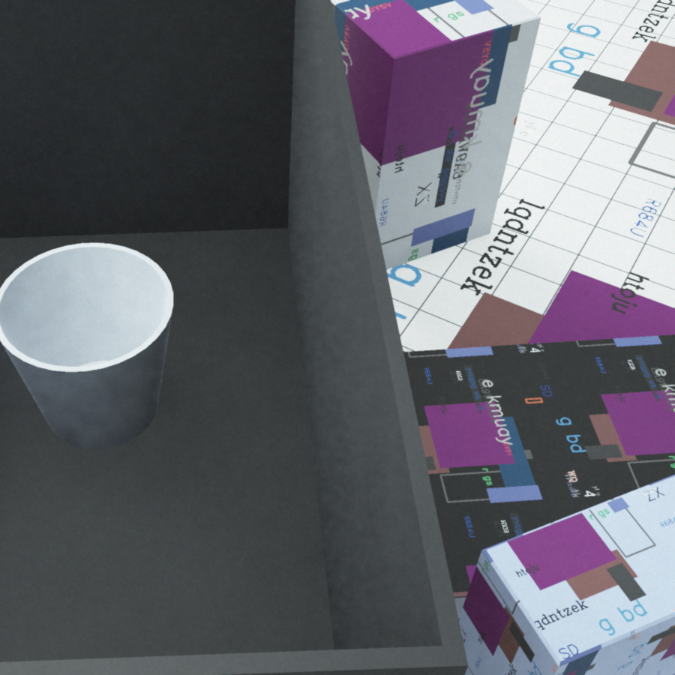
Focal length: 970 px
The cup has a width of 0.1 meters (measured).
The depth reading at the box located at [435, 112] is 0.64 meters.
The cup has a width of 0.1 meters.
